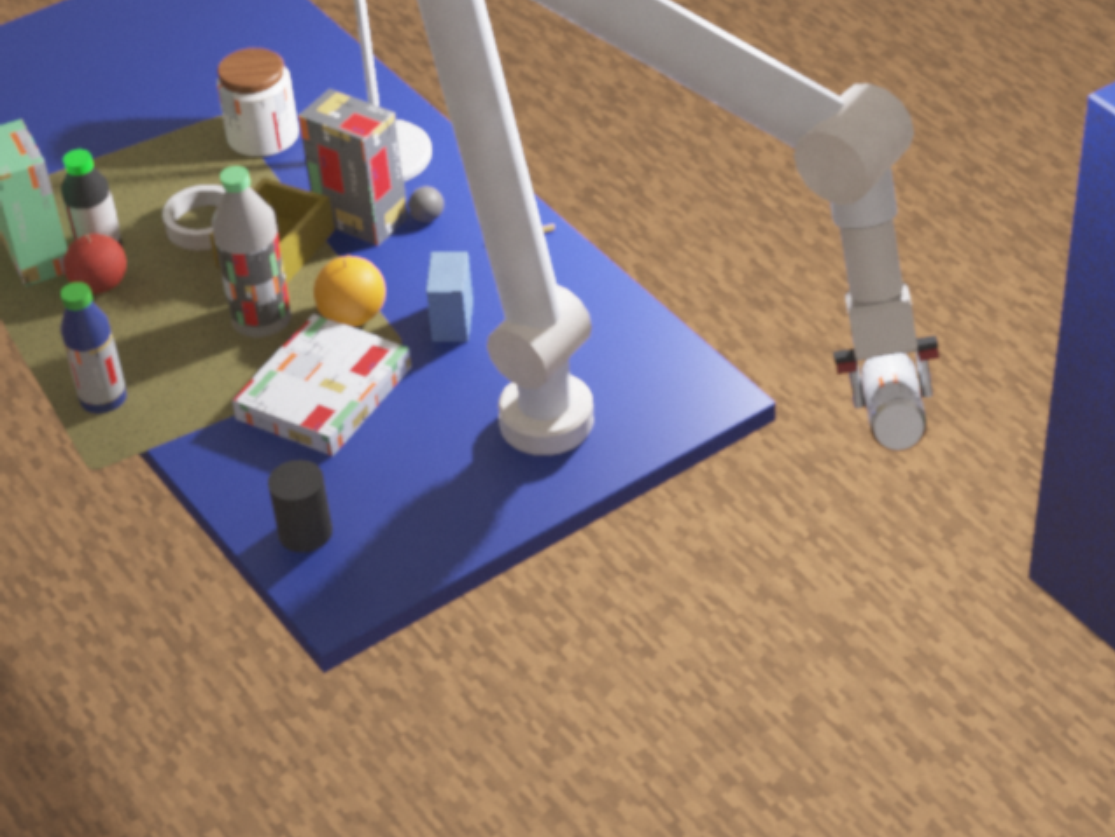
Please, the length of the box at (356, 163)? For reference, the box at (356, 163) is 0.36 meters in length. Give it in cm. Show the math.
Actual size = 36.0 cm (as stated)
No estimate is needed, so the answer is 36.0 cm.
